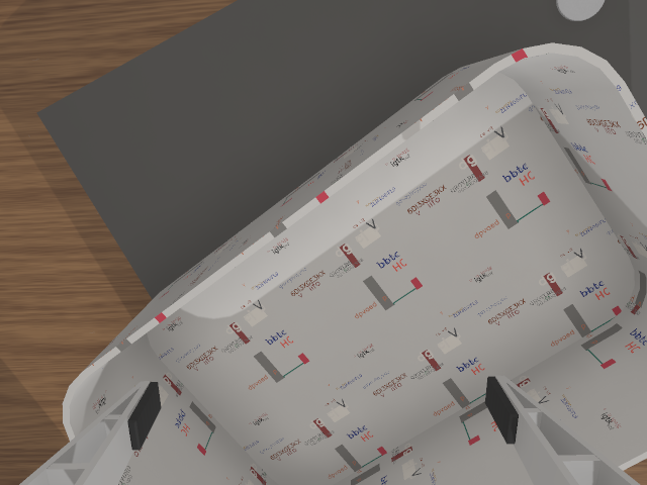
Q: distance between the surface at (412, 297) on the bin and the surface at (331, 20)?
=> 0.153m
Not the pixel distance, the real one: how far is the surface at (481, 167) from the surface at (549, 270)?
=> 0.07m
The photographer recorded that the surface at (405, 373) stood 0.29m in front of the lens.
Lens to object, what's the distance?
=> 0.29m
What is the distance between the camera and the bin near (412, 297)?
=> 0.276m
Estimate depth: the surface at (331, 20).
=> 0.24m
